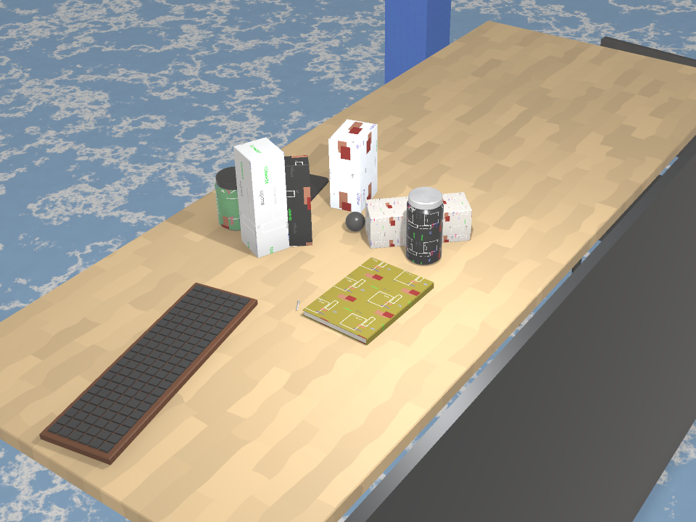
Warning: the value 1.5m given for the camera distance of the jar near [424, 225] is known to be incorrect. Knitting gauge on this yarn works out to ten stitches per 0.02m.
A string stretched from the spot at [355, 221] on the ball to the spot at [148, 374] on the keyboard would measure 0.55m.
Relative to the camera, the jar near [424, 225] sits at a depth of 1.83m.
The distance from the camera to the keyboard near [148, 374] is 1.62m.
